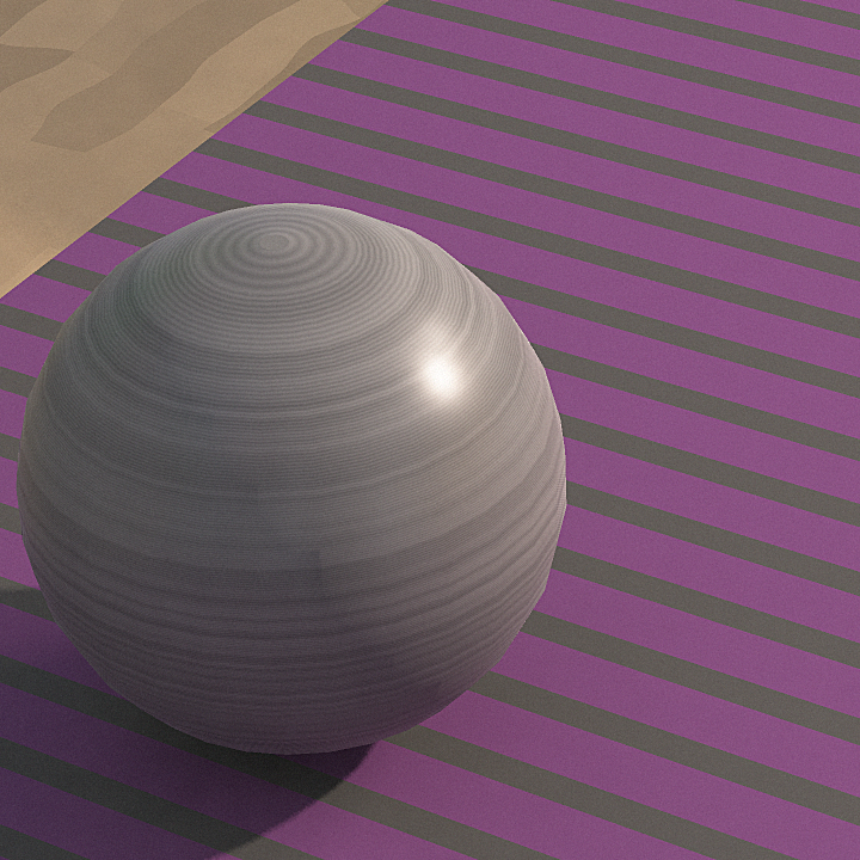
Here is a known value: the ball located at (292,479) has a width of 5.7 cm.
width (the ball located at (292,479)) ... 5.7 cm
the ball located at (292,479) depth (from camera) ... 39.4 cm
